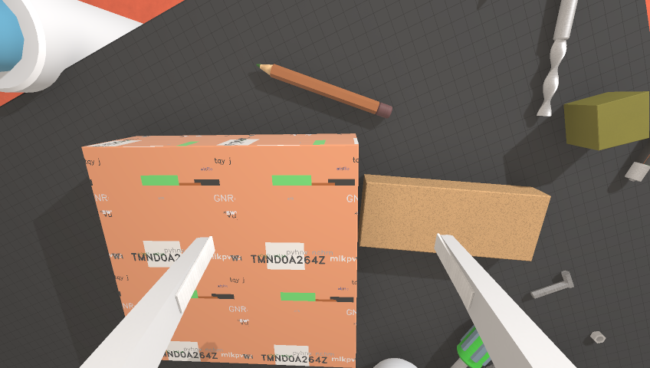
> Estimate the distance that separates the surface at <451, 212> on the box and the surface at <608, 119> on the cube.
Looks like 0.122 m.
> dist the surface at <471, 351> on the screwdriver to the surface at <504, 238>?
It comes to 0.123 m.
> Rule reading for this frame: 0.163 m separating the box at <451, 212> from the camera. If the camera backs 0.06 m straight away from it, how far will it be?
It works out to 0.223 m.
